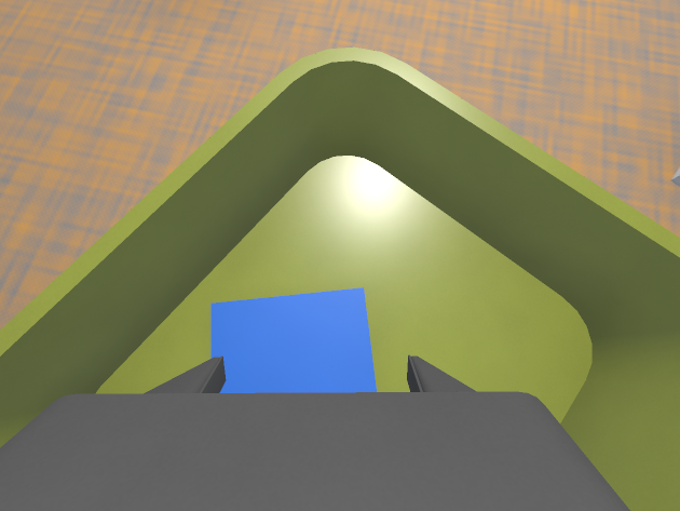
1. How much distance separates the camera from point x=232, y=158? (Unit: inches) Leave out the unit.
4.9
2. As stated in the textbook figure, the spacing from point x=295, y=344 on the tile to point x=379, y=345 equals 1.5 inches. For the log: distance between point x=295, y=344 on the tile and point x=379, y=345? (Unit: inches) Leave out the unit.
1.5
